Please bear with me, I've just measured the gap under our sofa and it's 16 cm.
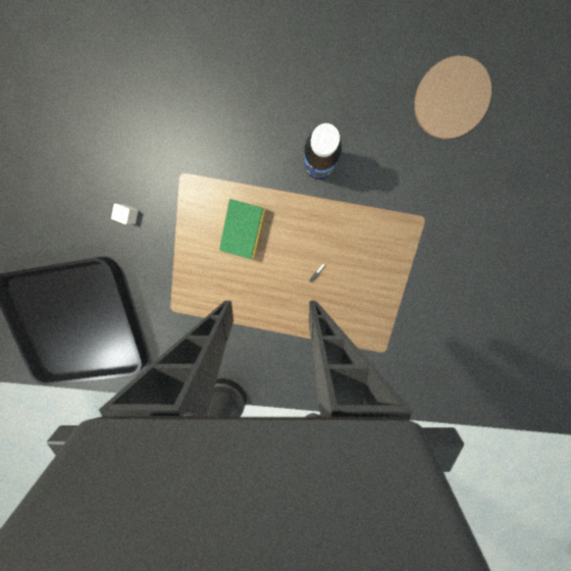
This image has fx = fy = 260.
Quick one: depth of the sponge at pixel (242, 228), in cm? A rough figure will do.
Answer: 42
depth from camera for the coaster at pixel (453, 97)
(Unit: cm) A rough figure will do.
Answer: 37
